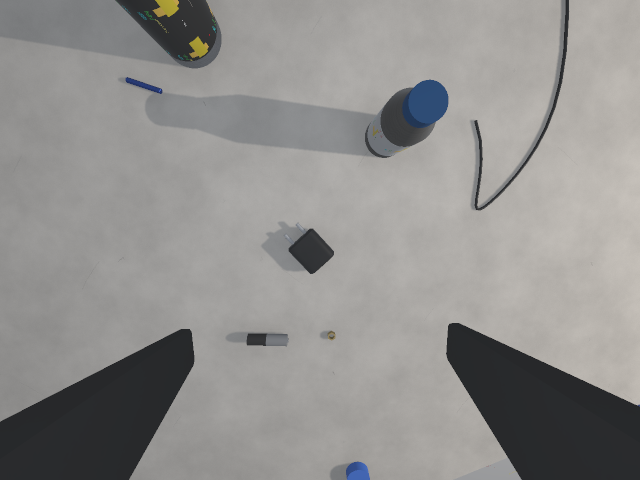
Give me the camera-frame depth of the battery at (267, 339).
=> 32.5 centimetres.
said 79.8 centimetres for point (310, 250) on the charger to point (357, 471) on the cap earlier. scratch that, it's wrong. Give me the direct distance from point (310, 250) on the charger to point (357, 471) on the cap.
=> 32 centimetres.
